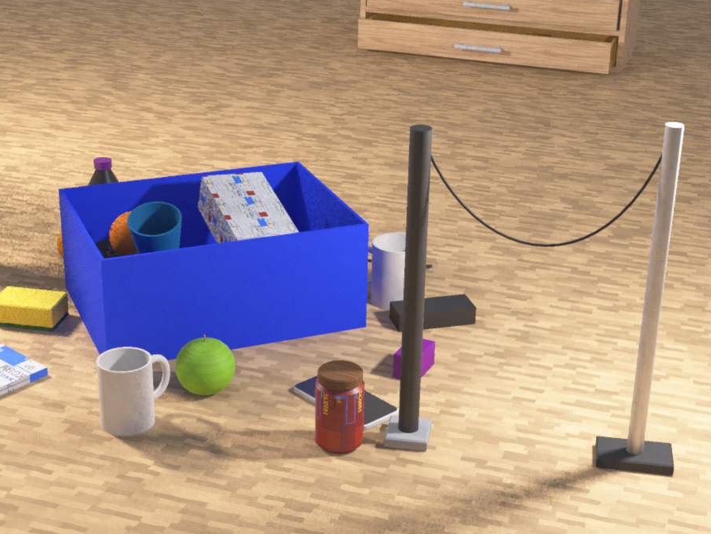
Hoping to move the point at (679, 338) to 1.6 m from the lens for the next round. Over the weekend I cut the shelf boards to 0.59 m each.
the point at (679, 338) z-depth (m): 2
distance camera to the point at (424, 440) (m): 1.68
